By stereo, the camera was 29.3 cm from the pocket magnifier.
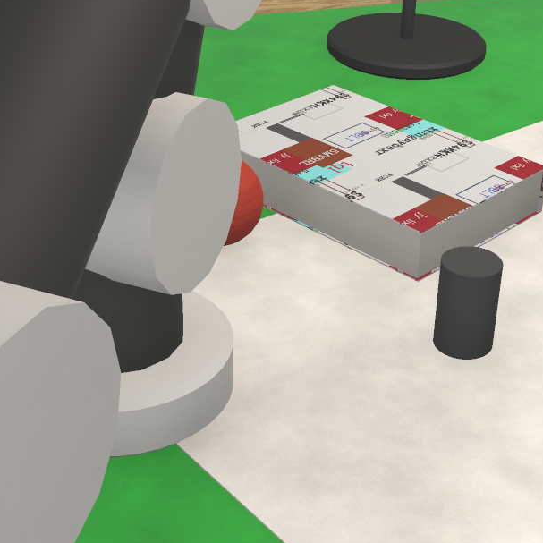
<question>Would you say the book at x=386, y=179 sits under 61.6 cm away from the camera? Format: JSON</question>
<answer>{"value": false}</answer>
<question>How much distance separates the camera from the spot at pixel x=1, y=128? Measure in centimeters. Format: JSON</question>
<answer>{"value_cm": 39.6}</answer>
